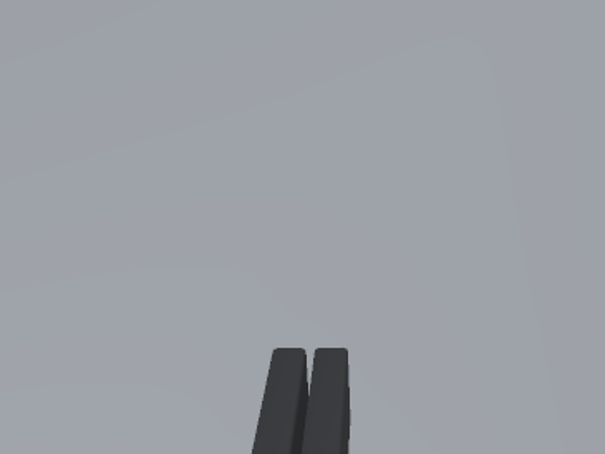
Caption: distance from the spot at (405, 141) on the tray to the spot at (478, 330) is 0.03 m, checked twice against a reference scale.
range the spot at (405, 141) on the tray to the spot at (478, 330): 0.03 m
